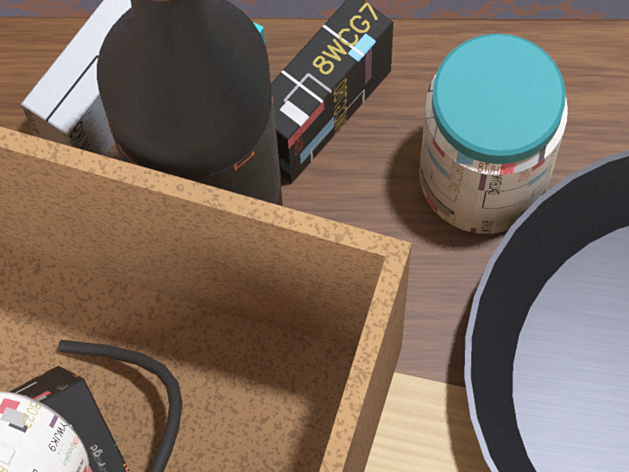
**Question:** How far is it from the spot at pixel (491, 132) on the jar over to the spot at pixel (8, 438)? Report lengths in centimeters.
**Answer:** ~27.5 cm

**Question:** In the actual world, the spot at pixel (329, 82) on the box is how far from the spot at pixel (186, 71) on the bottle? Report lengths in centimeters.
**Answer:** ~18.5 cm

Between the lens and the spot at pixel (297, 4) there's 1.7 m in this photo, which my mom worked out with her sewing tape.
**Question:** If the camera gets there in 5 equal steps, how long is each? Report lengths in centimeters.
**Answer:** 34 cm

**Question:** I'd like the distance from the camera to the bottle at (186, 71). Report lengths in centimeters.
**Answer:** ~78.6 cm

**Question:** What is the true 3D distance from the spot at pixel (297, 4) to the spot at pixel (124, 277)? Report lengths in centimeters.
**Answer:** ~76 cm

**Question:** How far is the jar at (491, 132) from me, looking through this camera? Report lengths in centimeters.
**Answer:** ~89.6 cm

